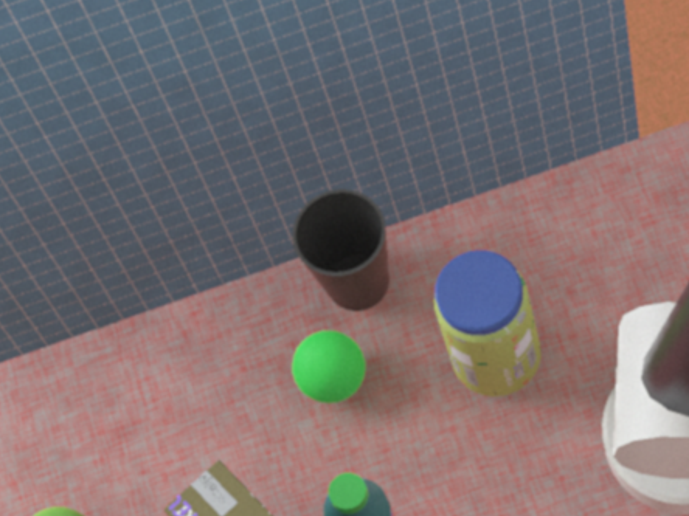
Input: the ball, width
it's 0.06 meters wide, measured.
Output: 0.06 meters
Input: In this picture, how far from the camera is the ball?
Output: 2.17 meters
